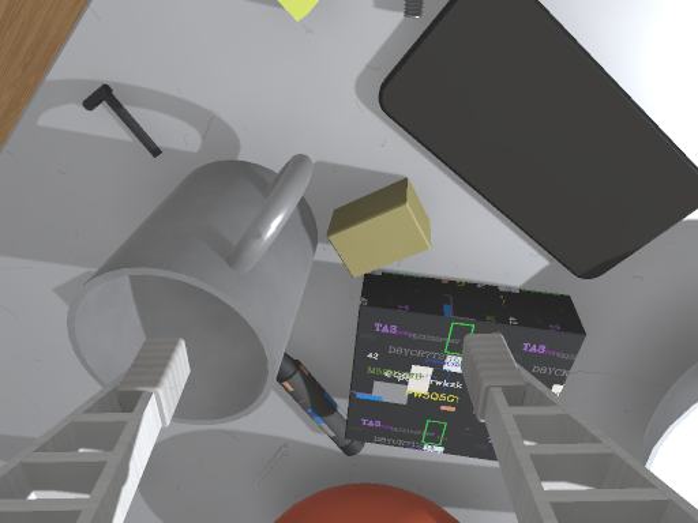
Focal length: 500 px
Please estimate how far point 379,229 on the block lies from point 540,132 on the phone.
8.2 centimetres
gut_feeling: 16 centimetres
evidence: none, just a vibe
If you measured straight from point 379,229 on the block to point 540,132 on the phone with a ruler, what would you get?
8.2 centimetres
